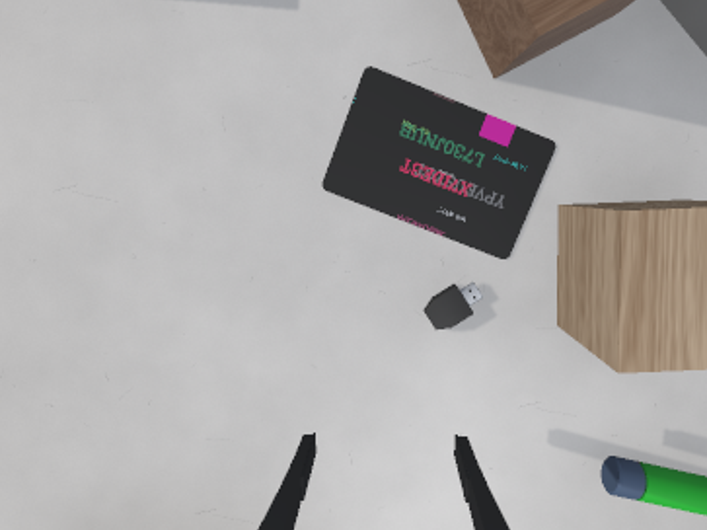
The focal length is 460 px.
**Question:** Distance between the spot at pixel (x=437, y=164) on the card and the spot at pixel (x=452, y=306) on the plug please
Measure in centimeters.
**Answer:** 6

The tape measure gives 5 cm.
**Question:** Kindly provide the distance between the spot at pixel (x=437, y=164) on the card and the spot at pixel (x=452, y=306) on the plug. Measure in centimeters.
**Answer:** 5

